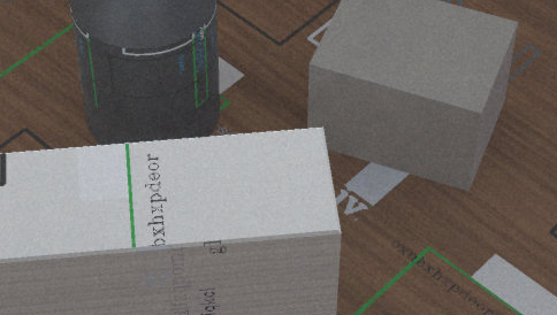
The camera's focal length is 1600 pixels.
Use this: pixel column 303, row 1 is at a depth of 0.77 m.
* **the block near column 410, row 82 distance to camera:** 0.67 m
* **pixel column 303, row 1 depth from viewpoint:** 0.77 m
